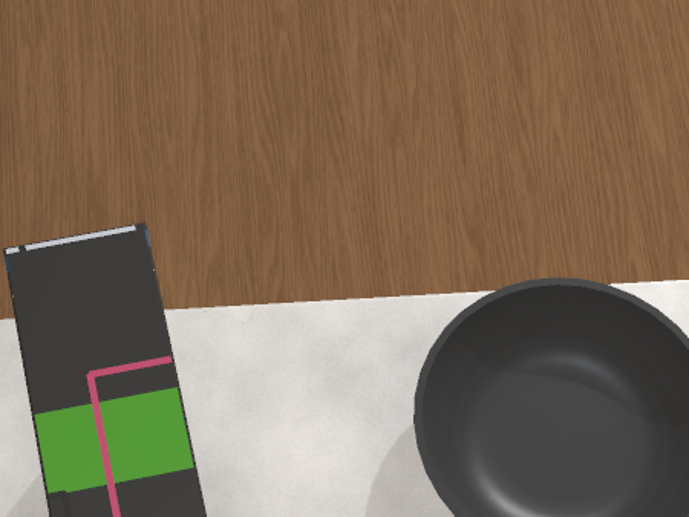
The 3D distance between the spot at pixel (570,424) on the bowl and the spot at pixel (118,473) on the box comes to 24.4 centimeters.
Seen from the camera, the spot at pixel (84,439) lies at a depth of 49.8 centimeters.
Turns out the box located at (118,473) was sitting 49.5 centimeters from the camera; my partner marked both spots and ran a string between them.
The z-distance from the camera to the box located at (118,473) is 49.5 centimeters.
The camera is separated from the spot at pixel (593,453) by 68.8 centimeters.
